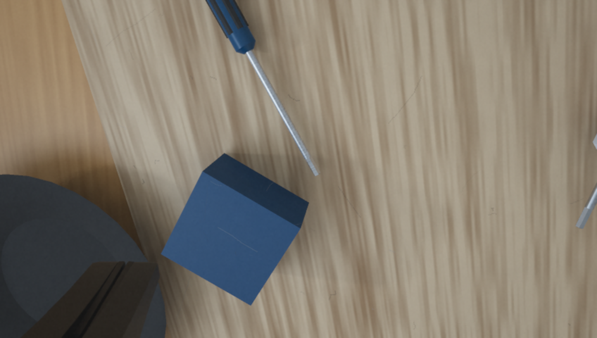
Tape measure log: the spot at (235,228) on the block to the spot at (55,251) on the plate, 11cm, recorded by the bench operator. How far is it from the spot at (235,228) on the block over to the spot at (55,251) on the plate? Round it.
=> 11cm
